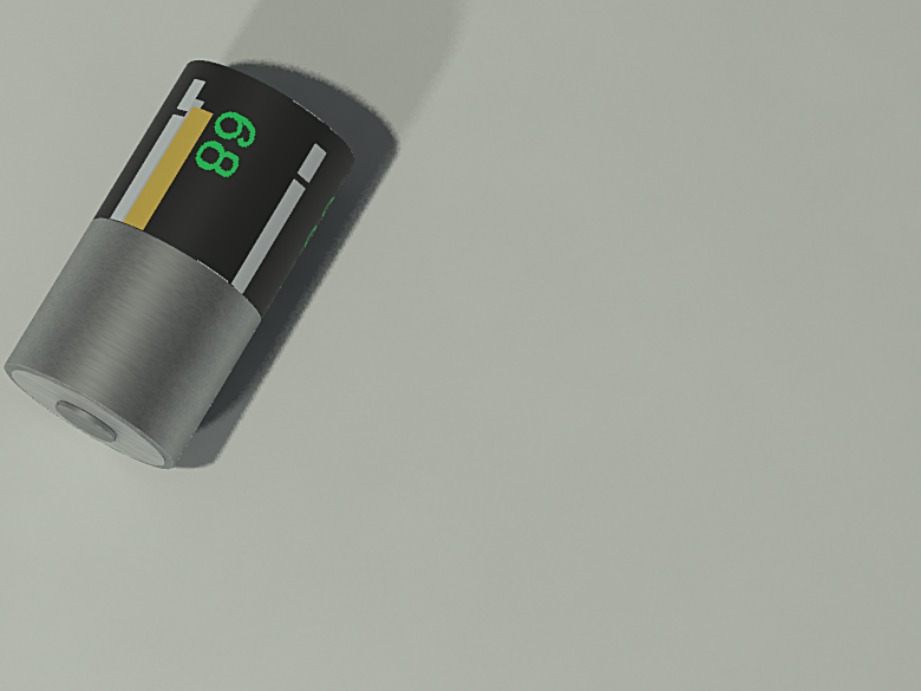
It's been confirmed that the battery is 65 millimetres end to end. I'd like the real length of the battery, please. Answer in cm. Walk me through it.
Real size = 6.5 cm (your figure)
There's nothing to calculate: the length is 6.5 cm.
